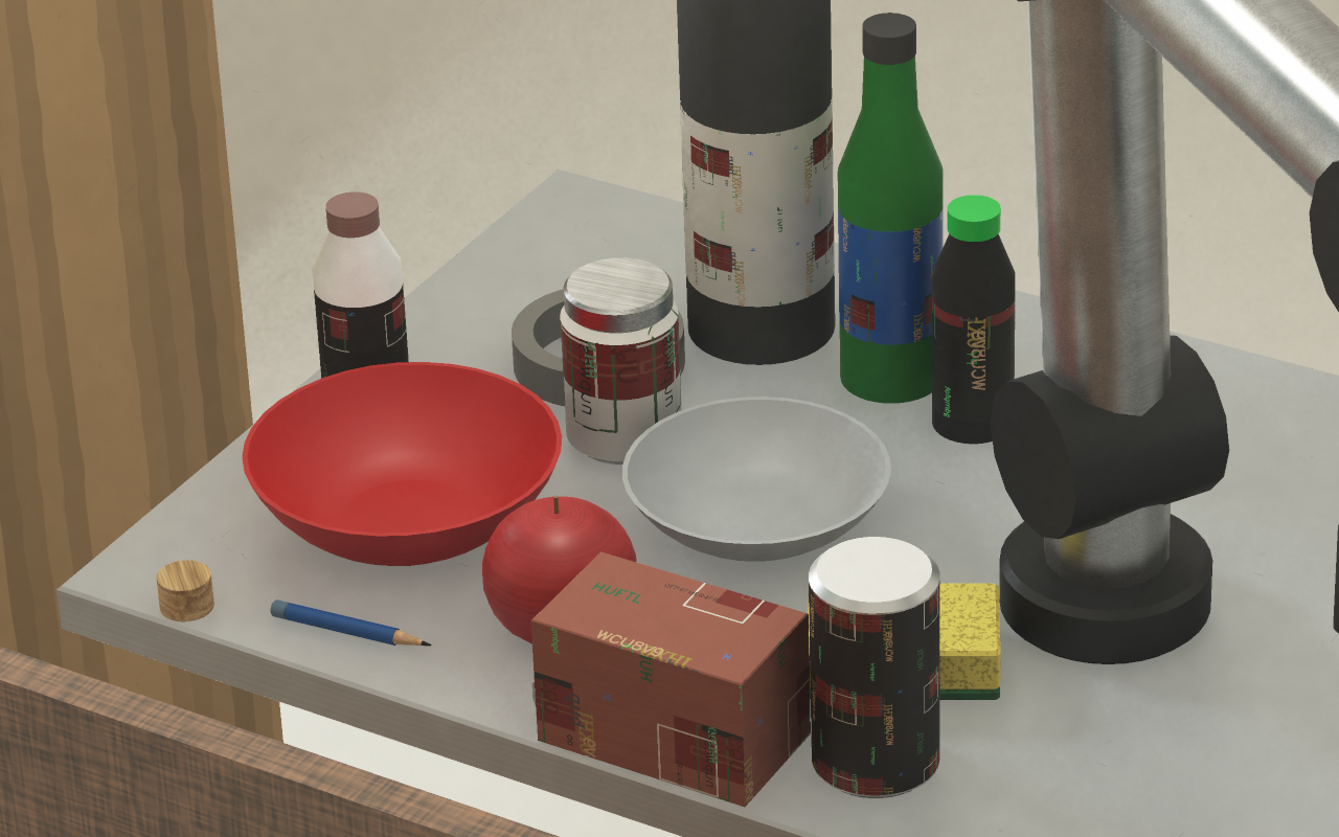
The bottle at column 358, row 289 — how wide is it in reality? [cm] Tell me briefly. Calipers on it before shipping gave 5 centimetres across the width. 5 centimetres wide.
